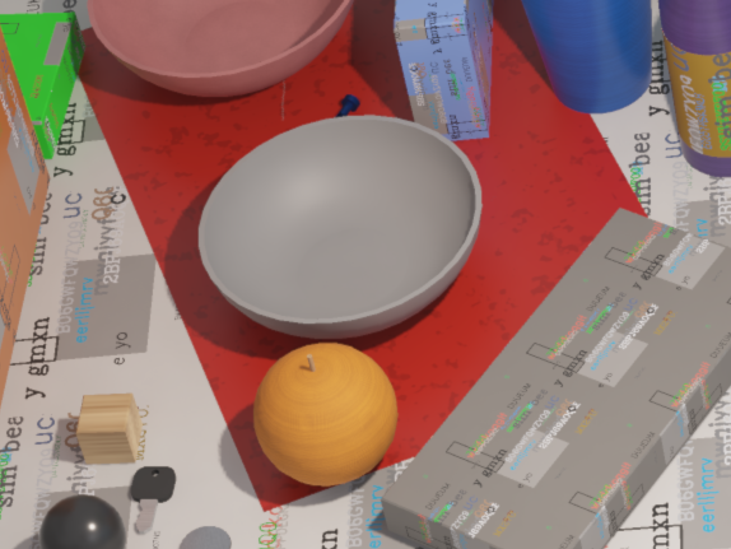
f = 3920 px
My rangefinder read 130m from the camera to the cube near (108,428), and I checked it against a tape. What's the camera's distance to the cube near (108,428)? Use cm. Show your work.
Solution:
130m can't be right, so I'll go by the picture.
Physical size ≈ 3.3 cm
Edges: (77, 429), (140, 429)
Size in pixels = 140 - 77 = 63 px
Depth = focal length · physical size / size in pixels = 3920 · 3.3 / 63 = 205.3 cm
